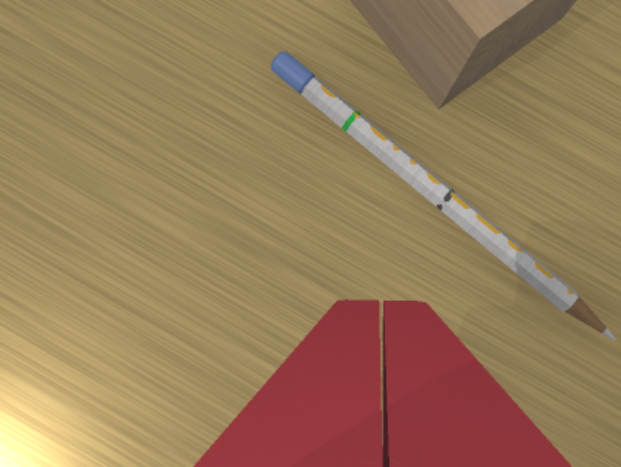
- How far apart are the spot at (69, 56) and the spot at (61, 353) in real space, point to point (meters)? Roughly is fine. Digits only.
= 0.09
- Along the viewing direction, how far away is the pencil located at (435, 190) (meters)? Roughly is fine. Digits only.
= 0.21
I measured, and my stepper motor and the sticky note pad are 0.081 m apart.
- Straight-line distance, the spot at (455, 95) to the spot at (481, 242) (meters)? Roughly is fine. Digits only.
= 0.05
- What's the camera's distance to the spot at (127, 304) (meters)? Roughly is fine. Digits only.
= 0.21
